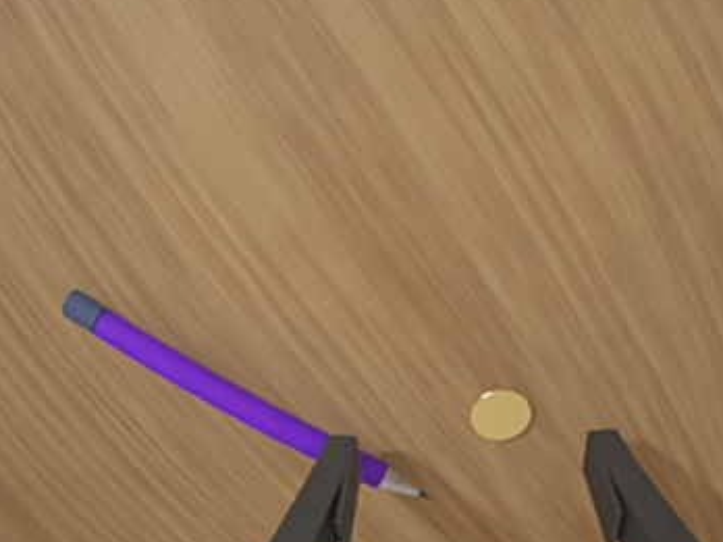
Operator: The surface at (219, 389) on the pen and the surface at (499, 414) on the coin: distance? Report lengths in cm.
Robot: 9.2 cm
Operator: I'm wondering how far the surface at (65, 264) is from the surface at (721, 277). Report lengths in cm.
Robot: 21.7 cm
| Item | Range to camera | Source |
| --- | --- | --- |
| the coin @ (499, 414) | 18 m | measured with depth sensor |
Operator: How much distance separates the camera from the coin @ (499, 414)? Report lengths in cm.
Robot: I think there's been a mix-up: it looks like 18.5 cm, not 18 m.
